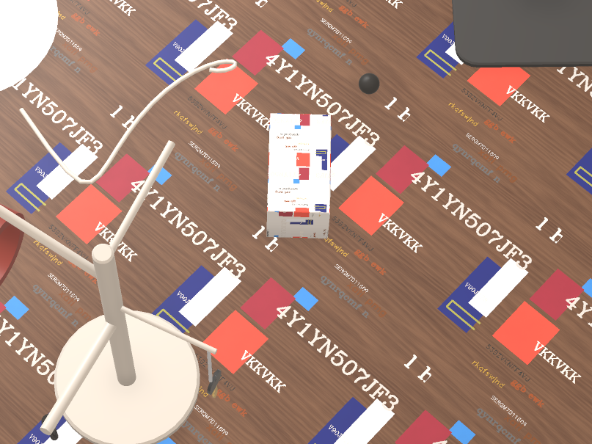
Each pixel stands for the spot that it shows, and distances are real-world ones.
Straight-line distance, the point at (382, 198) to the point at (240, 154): 0.17m.
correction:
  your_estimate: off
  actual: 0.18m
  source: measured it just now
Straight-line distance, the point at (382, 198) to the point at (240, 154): 0.18m.
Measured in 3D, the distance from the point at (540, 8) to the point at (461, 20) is 0.1m.
